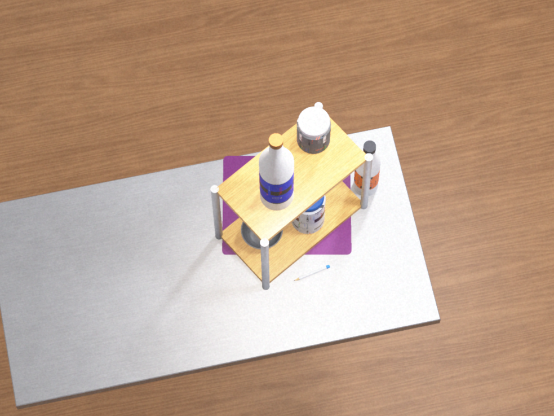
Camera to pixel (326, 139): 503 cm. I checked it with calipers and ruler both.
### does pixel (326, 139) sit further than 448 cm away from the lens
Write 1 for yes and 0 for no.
1

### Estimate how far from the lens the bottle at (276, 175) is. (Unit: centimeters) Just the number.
480

